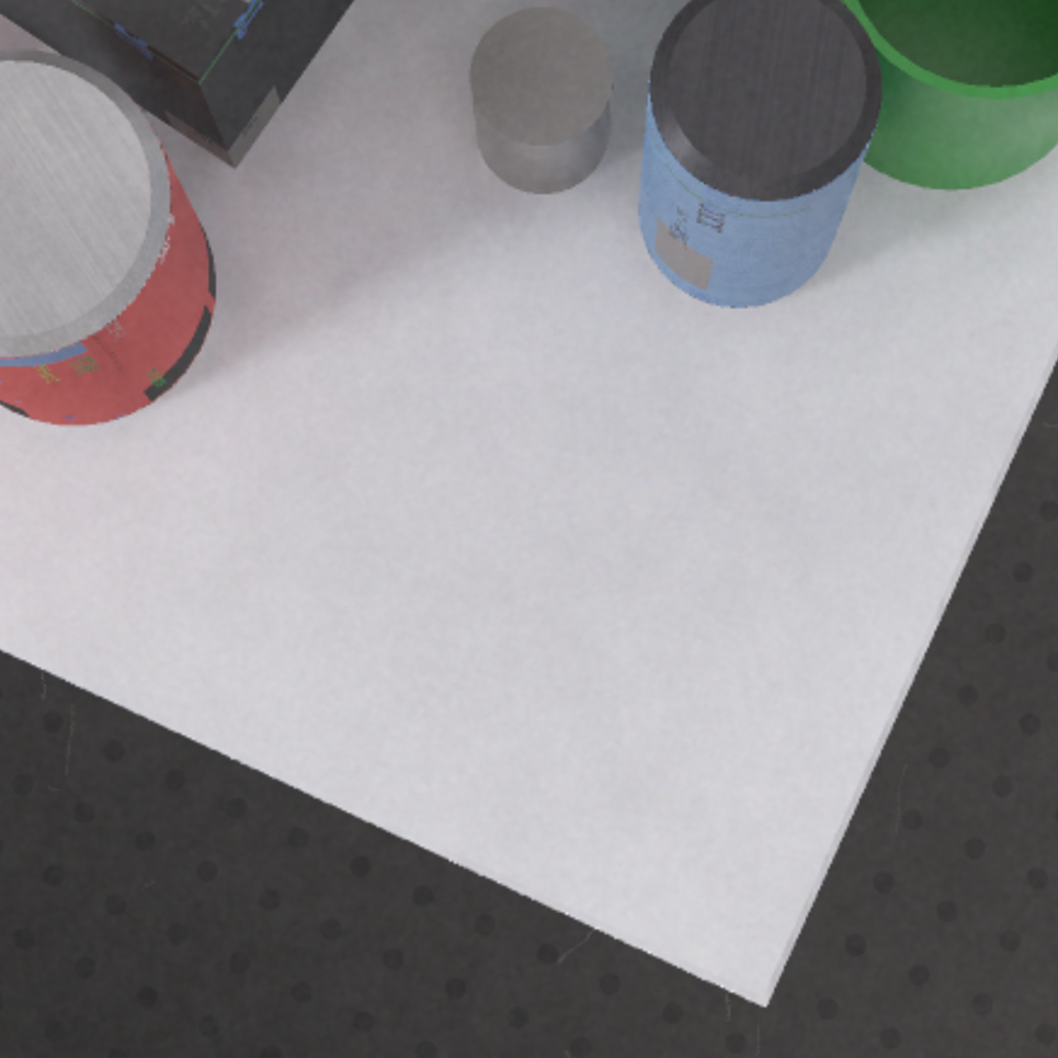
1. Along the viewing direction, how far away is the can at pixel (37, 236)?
approx. 770 mm
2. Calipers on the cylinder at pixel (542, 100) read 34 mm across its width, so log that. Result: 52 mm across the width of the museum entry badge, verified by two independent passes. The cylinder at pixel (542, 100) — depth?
approx. 826 mm
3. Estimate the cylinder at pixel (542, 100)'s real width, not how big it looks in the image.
34 mm
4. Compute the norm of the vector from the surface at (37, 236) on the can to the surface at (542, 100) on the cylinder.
approx. 138 mm
